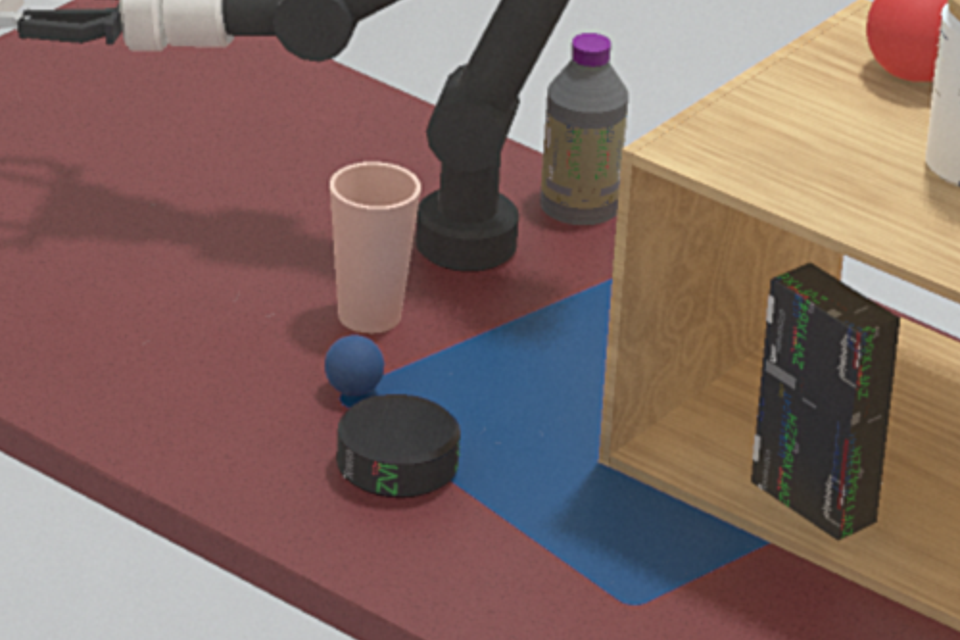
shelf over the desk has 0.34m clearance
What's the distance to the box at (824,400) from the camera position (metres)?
2.9m.
